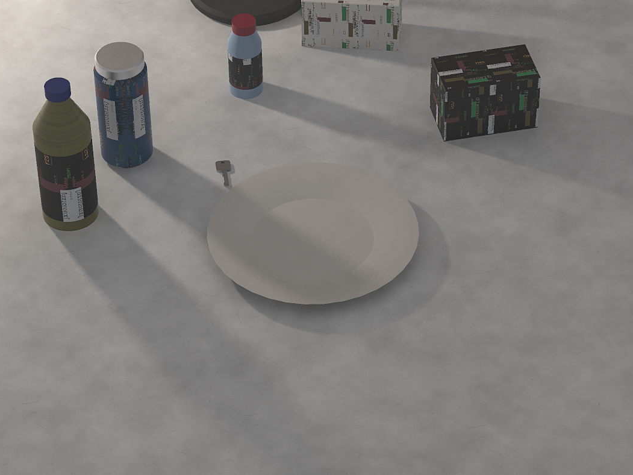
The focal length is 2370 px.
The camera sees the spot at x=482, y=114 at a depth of 2.92 m.
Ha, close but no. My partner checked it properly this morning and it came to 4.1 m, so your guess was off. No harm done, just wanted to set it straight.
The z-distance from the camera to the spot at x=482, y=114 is 4.1 m.
